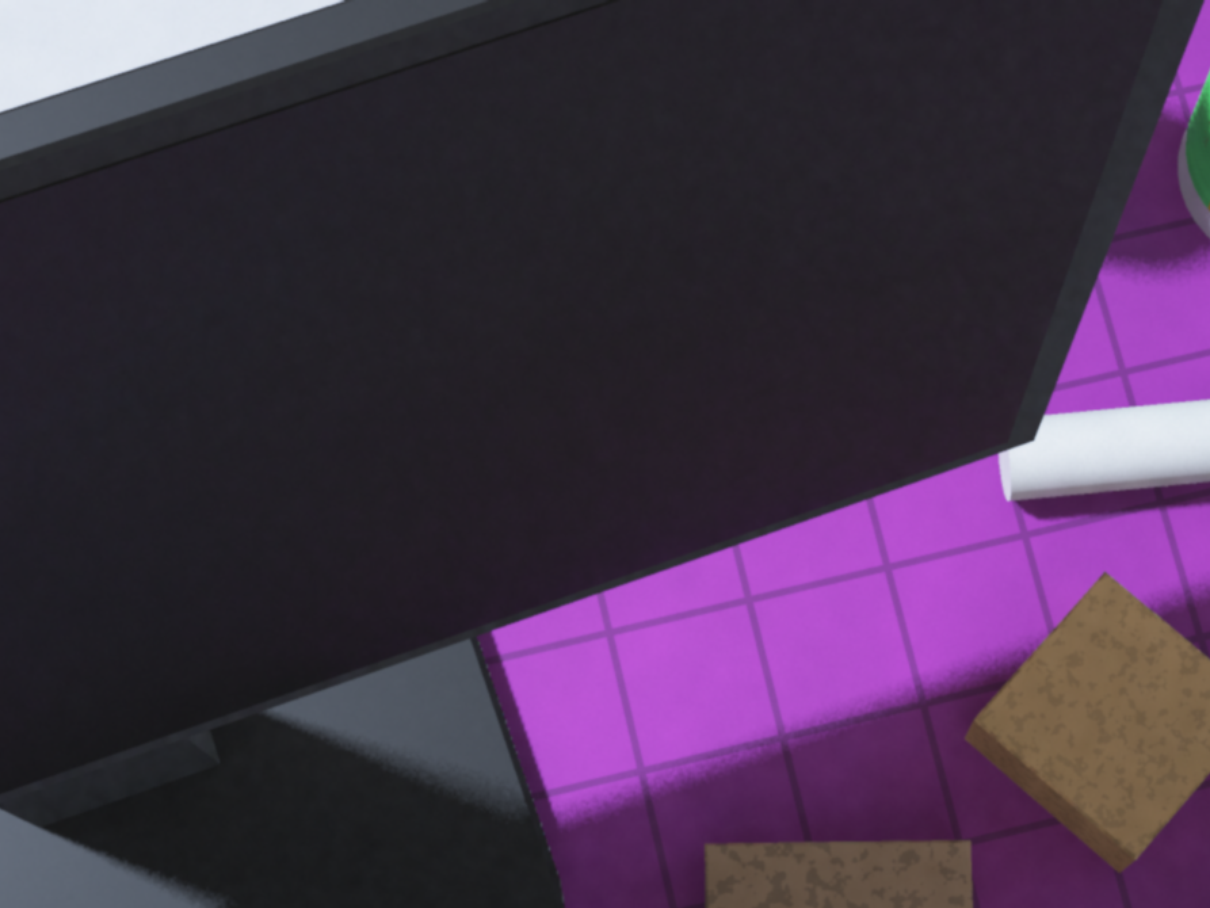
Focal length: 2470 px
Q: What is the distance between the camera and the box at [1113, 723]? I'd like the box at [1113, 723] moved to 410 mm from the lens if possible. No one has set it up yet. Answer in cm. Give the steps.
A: Physical size ≈ 6.0 cm
Edge pixels: (1033, 652), (1193, 790)
Size in pixels = √((1193 − 1033)² + (790 − 652)²) = 211 px
Distance from the camera = focal length × physical size / size in pixels = 2470 × 6.0 / 211 = 70.2 cm
